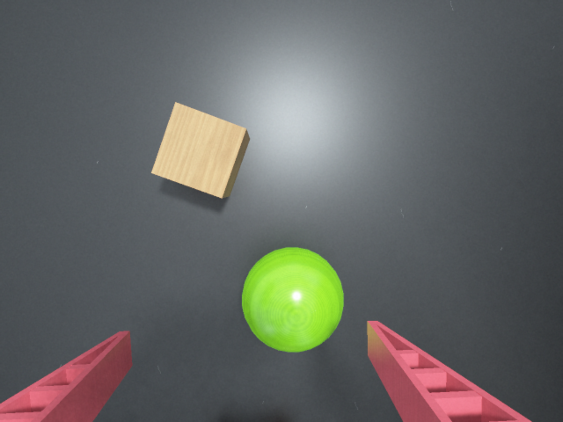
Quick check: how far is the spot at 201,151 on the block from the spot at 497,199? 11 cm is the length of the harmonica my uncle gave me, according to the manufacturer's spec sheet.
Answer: roughly 22.2 cm
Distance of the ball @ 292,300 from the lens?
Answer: roughly 19.2 cm
